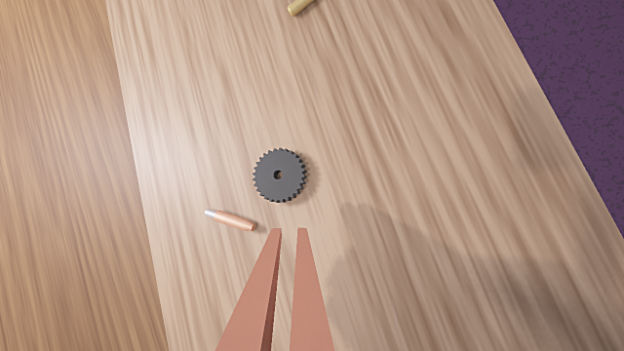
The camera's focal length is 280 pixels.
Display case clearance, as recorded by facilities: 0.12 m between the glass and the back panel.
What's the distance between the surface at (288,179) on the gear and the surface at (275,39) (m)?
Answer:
The Euclidean distance from the surface at (288,179) on the gear to the surface at (275,39) measures 0.124 metres.
